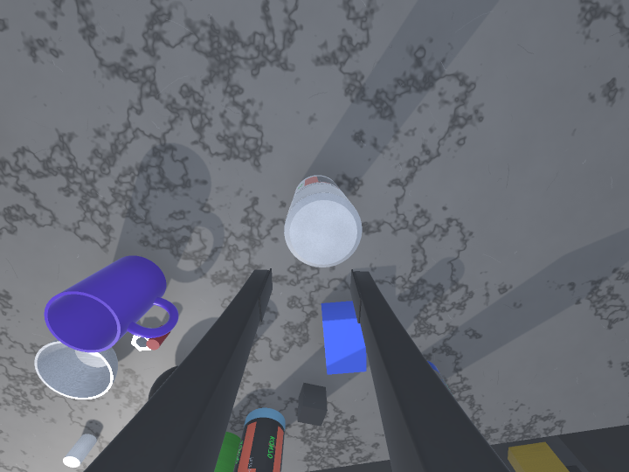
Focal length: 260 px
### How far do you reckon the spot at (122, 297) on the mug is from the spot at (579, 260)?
21 inches

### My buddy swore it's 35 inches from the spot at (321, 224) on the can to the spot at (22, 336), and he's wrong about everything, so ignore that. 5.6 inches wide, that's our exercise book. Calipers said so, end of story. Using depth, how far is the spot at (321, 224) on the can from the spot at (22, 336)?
18.2 inches

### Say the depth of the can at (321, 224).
6.7 inches

